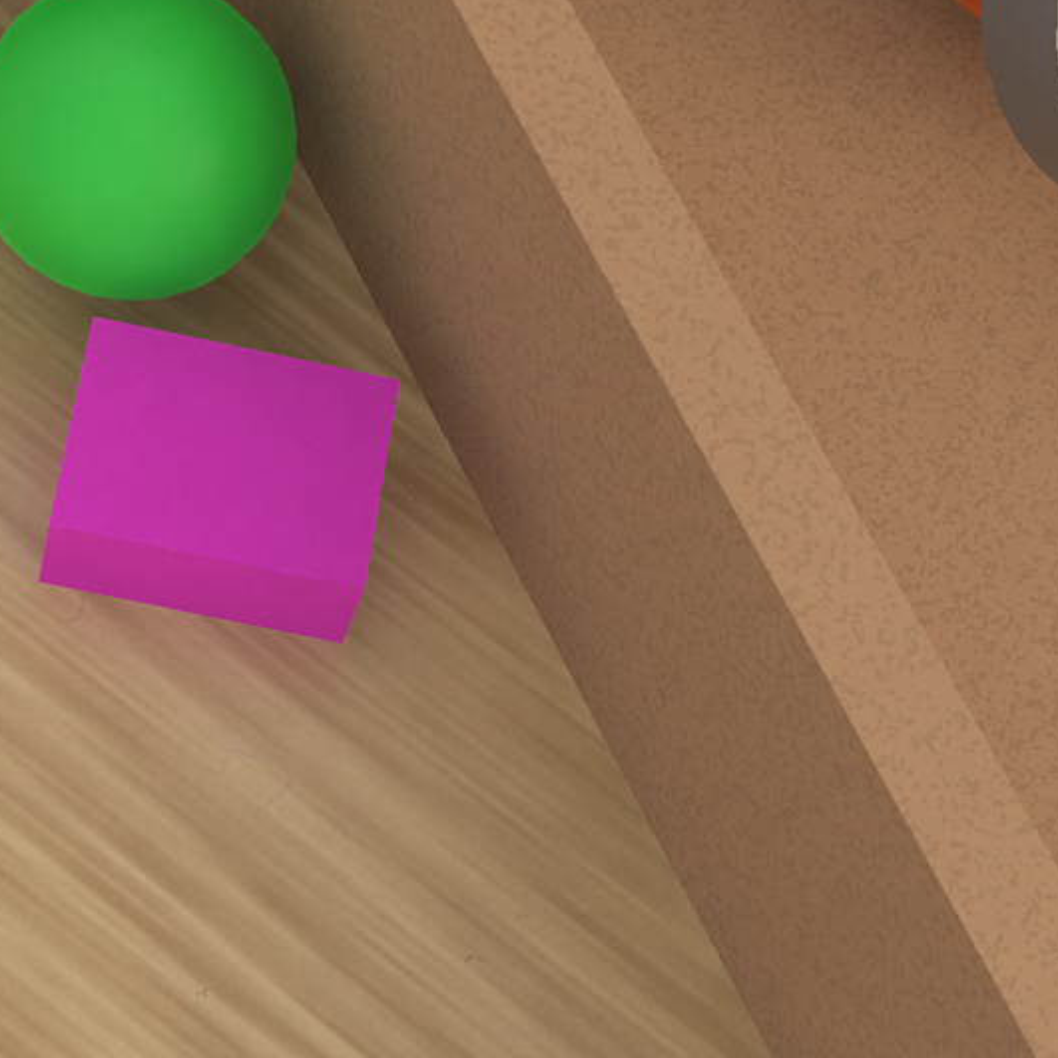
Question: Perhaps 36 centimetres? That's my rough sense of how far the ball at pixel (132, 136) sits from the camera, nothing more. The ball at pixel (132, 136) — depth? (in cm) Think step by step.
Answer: True size ≈ 4.2 cm
Endpoints: (15, 20), (247, 252)
Size in the image = √((247 − 15)² + (252 − 20)²) = 328 px
Focal length ≈ 3720 px
Depth = focal length × true size ÷ size in the image = 3720 × 4.2 ÷ 328 = 47.6 cm
